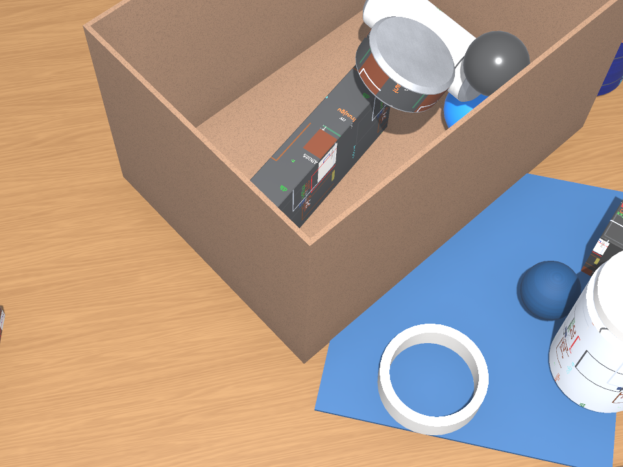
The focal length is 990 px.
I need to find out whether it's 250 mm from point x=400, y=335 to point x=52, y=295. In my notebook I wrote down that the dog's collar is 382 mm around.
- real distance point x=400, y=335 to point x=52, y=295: 315 mm
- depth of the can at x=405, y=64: 843 mm
